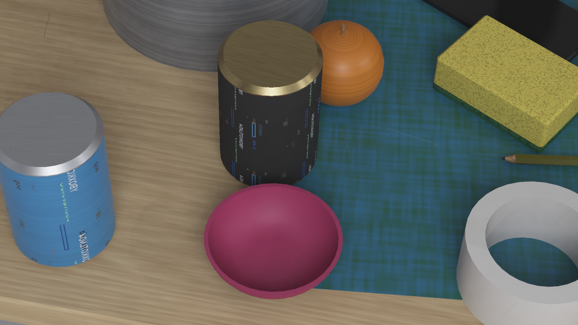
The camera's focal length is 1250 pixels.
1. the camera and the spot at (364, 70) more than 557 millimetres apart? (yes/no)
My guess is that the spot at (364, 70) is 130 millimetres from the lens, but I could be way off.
yes
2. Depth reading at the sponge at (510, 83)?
962 millimetres, roughly.
